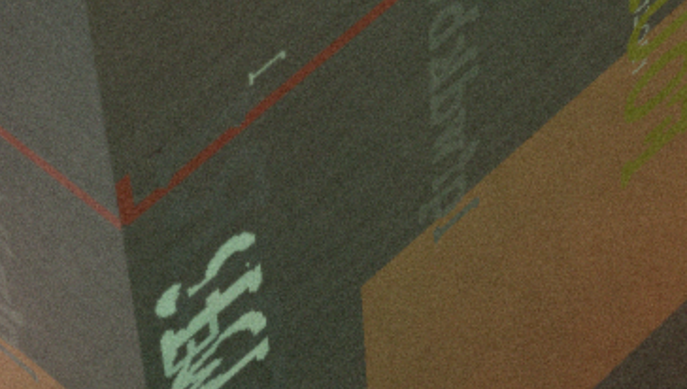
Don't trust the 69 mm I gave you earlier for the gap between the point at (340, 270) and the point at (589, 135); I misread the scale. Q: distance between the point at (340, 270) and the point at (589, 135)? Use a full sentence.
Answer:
The direct distance between the point at (340, 270) and the point at (589, 135) works out to 43 mm.
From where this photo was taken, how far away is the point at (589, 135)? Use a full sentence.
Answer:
The range from the camera to the point at (589, 135) is 363 mm.
